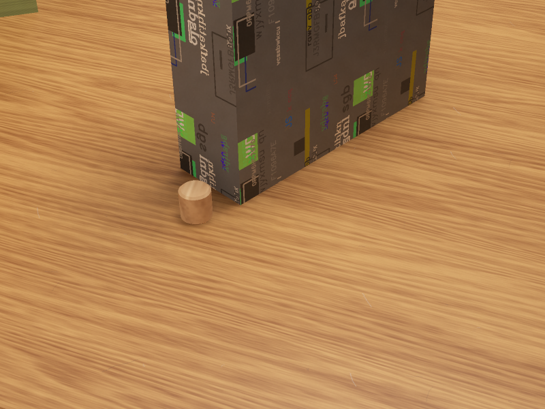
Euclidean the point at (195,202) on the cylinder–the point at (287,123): 0.08 m
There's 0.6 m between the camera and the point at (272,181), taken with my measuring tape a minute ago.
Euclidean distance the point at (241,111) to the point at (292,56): 0.05 m
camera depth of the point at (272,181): 0.6 m
